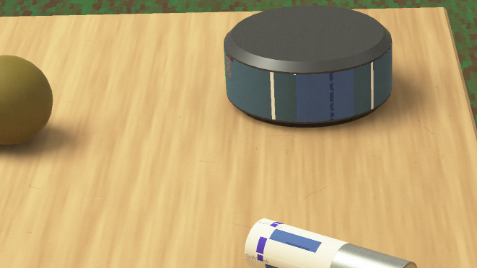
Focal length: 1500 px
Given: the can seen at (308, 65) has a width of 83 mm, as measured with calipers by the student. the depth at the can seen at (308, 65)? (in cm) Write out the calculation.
True size ≈ 8.3 cm (given)
Endpoints: (224, 66), (391, 66)
Apparent size = 391 − 224 = 167 px
Distance = focal length × true size ÷ apparent size = 1500 × 8.3 ÷ 167 = 74.6 cm
